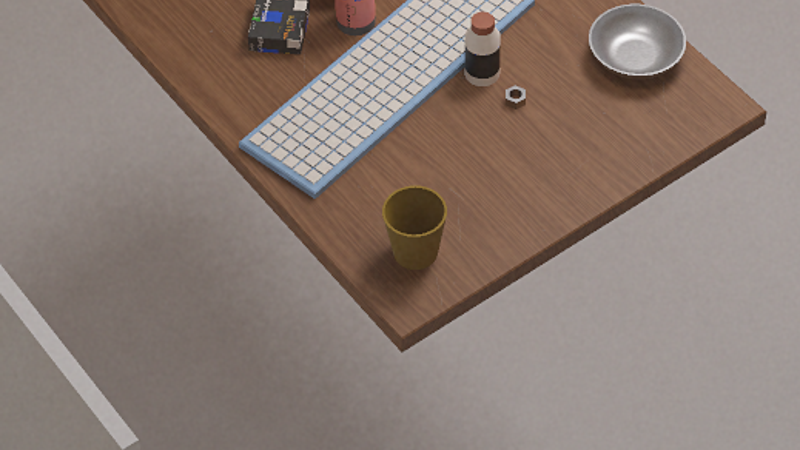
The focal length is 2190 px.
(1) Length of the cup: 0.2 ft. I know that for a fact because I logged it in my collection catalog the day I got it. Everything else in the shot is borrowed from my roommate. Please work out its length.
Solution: 0.2 ft.
